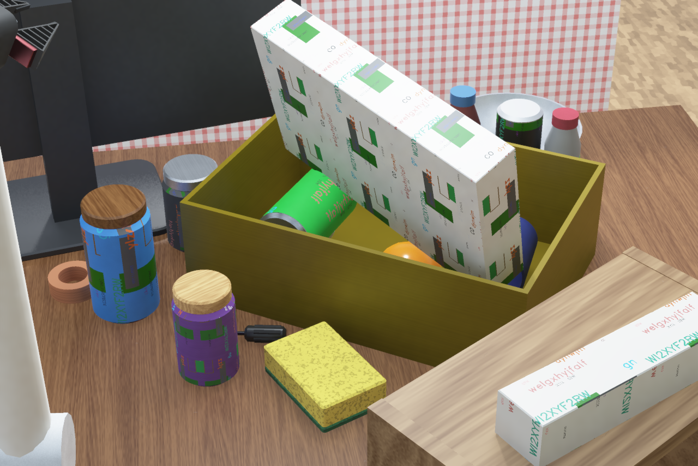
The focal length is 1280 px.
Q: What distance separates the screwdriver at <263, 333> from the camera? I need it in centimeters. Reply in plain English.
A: Approximately 132.2 centimeters.
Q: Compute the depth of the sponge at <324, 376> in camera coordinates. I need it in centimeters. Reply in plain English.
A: 123.8 centimeters.
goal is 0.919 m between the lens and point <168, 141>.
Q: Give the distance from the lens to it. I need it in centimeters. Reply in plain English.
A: About 200.9 centimeters.
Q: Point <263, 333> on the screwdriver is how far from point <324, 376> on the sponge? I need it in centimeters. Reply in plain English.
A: Roughly 11.1 centimeters.
